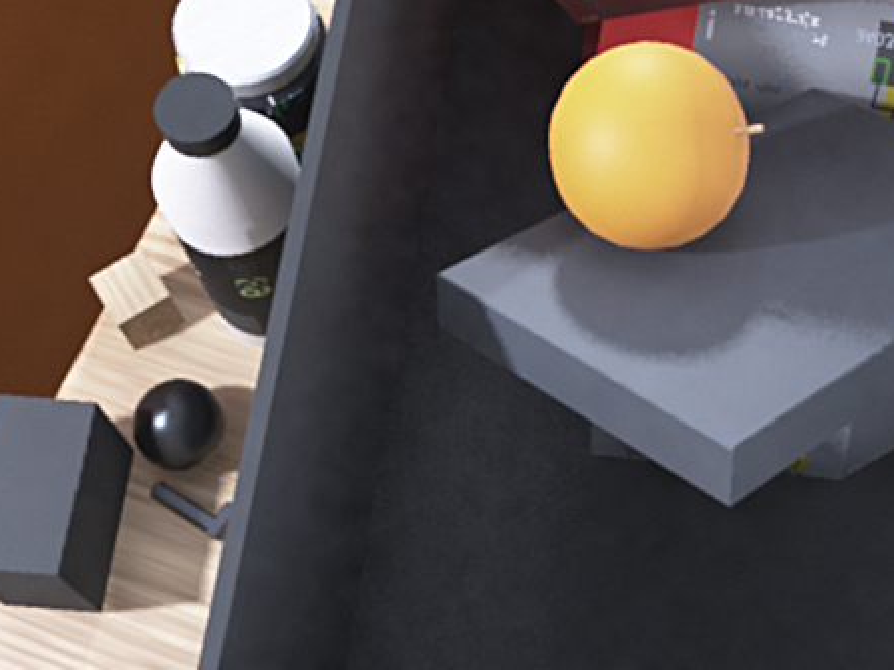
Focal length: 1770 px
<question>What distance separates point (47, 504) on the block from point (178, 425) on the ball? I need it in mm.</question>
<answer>64 mm.</answer>
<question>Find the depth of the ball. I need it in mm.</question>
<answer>747 mm.</answer>
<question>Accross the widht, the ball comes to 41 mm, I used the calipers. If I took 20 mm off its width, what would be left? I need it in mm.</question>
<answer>21 mm.</answer>
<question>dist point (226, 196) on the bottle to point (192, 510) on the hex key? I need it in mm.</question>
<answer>173 mm.</answer>
